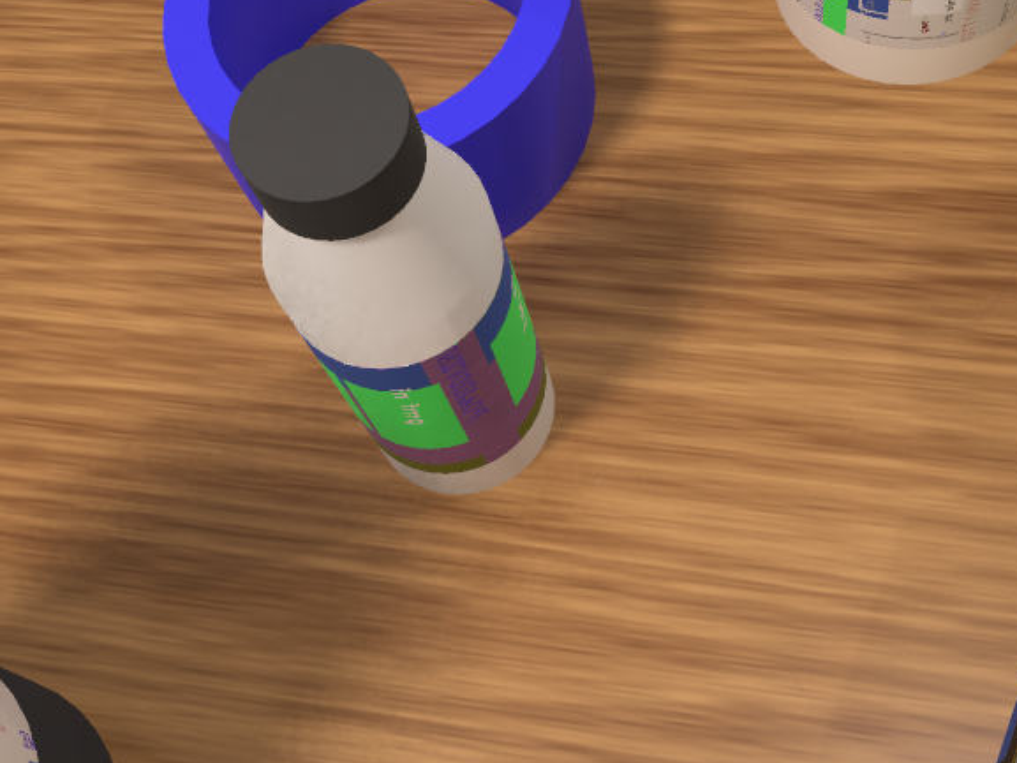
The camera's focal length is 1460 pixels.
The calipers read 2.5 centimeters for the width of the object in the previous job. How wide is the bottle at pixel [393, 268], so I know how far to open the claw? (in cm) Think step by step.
Distance from the camera ≈ 26.7 cm
Edges: (299, 333), (489, 204)
Size in the image = √((489 - 299)² + (333 - 204)²) = 230 px
Actual size = distance from the camera × size in the image / focal length = 26.7 × 230 / 1460 = 4.2 cm
